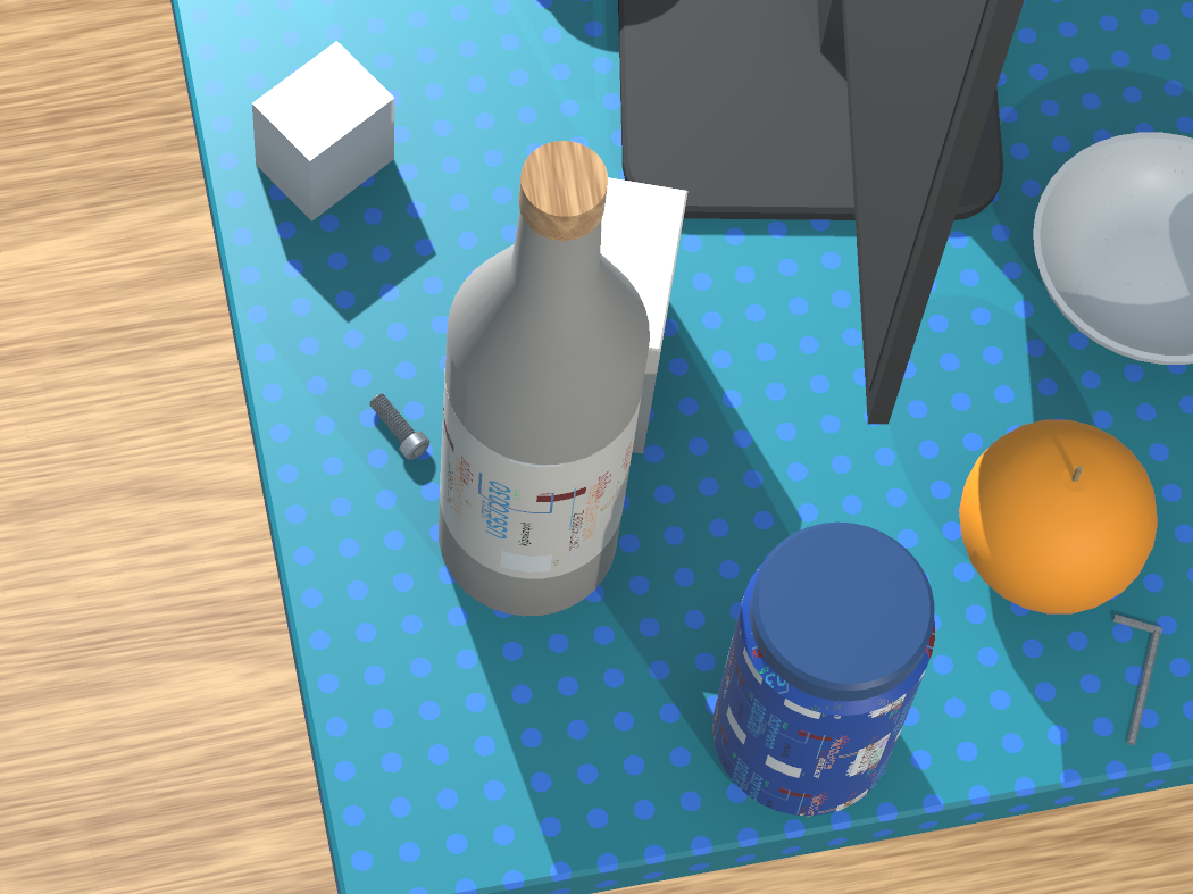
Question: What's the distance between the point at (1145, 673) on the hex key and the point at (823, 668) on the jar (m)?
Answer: Around 0.21 m.

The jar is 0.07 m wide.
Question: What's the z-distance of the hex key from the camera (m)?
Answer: 1.36 m from the camera.

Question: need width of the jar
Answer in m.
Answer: 0.07 m wide.

